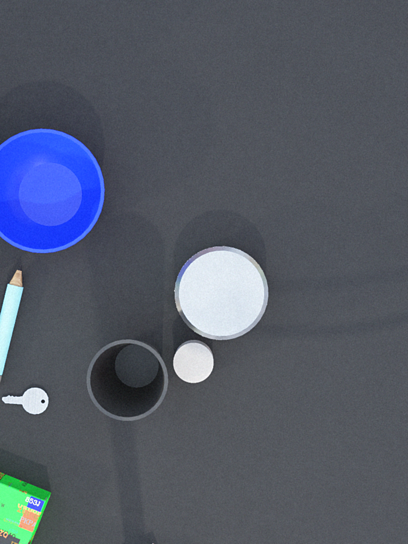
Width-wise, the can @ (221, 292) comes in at 8.4 cm.
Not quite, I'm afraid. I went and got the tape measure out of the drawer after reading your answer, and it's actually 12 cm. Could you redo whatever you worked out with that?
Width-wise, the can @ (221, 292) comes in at 12 cm.
